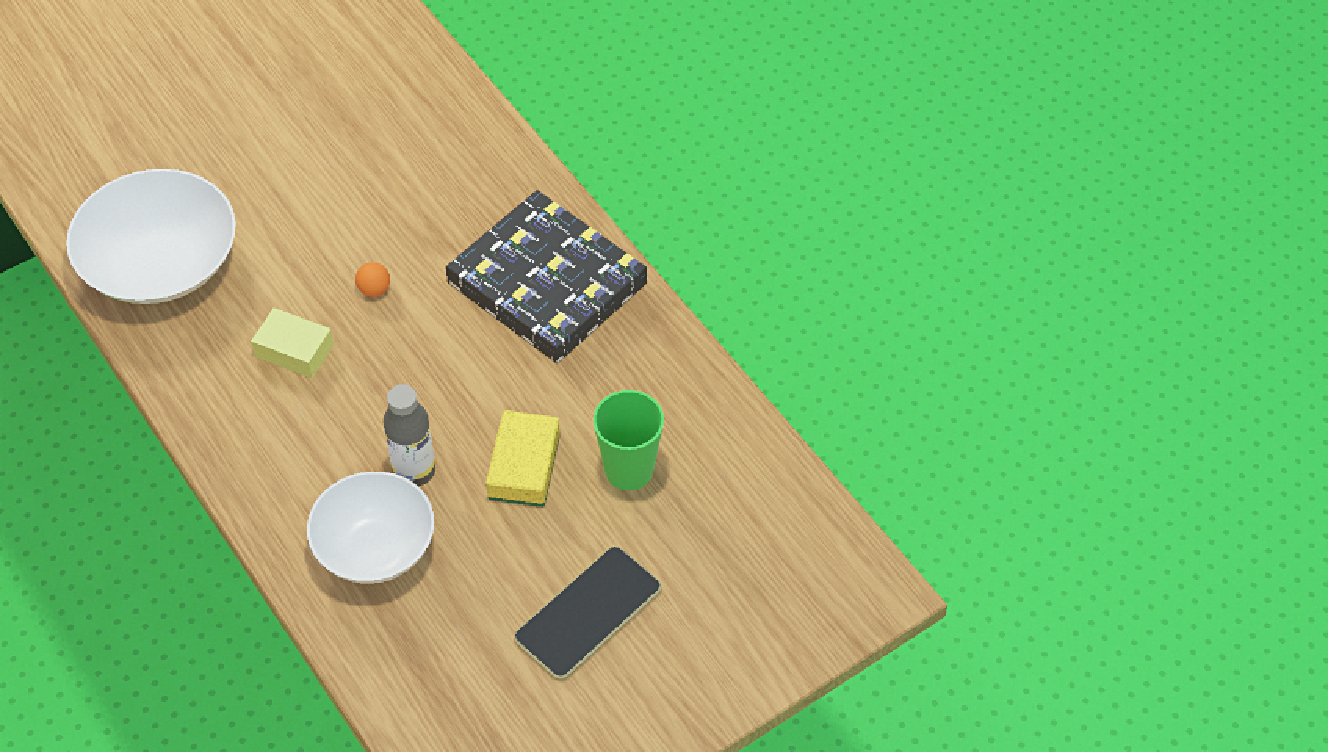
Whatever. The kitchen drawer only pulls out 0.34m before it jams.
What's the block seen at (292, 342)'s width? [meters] 0.06m, roughly.
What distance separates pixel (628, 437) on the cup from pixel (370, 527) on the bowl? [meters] About 0.29m.
